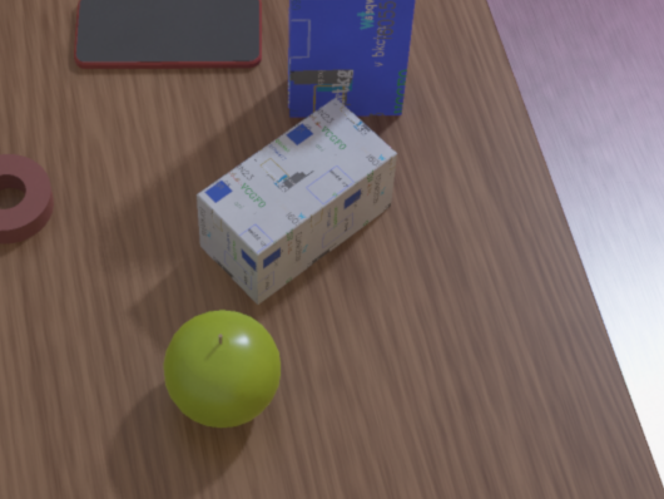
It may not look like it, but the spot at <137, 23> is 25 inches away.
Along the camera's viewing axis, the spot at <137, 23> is 25 inches out.
